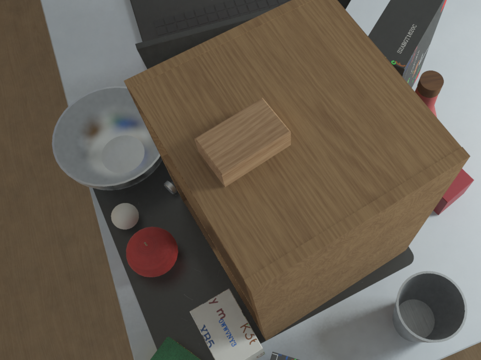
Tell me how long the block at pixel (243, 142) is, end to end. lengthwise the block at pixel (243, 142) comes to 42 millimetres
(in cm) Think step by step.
Physical size = 4.2 cm, as given
Answer: 4.2 cm
